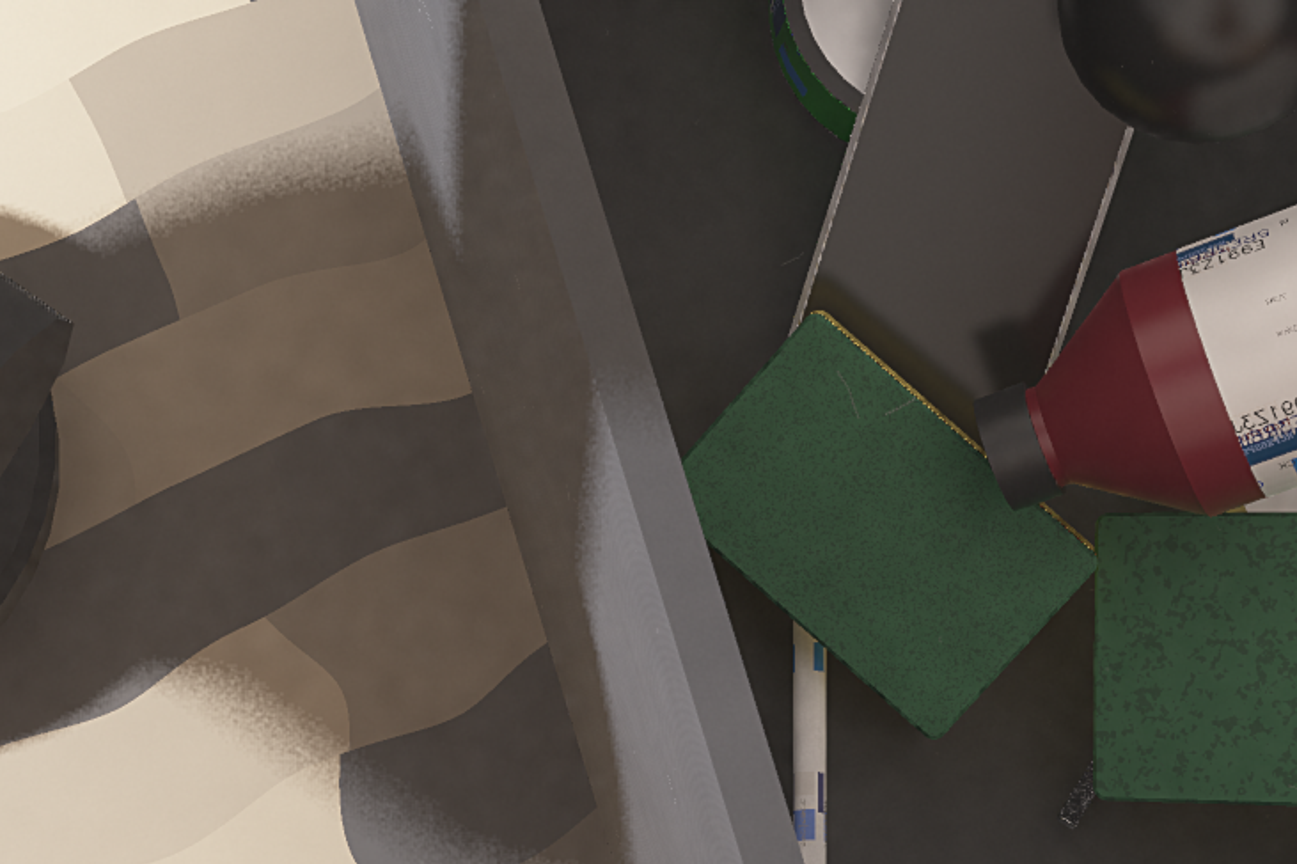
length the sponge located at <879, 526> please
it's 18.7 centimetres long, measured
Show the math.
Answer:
Actual size = 18.7 cm (as stated)
There's nothing to calculate: the length is 18.7 cm.
